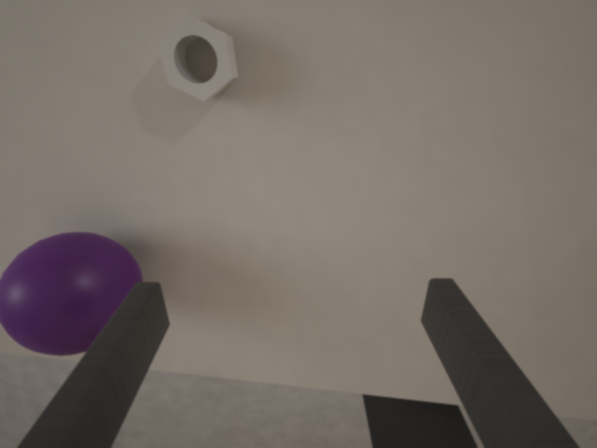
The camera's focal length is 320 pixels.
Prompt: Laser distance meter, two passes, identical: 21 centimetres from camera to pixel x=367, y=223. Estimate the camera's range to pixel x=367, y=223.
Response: The answer is 21 centimetres.

